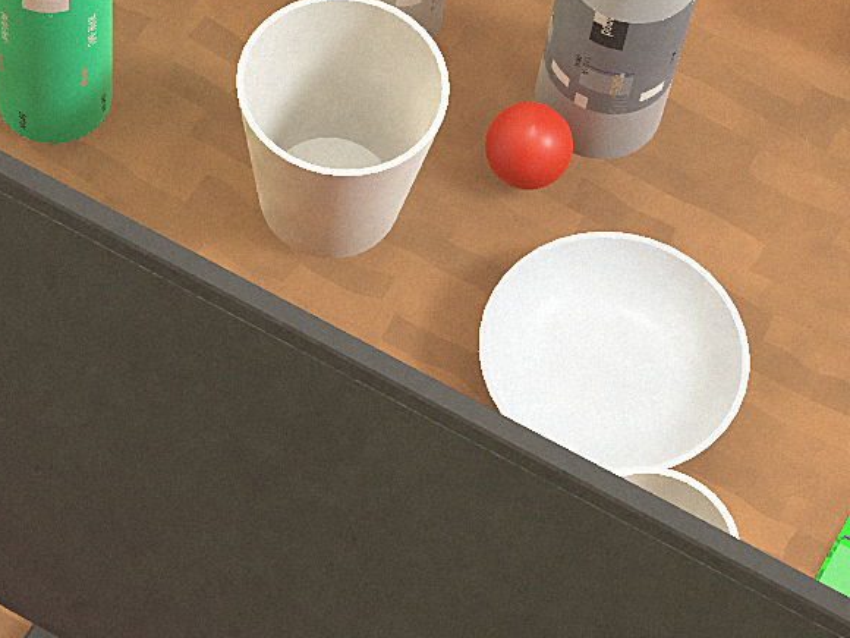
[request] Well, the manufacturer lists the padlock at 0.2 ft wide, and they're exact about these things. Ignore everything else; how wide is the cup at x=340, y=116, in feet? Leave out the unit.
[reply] 0.3
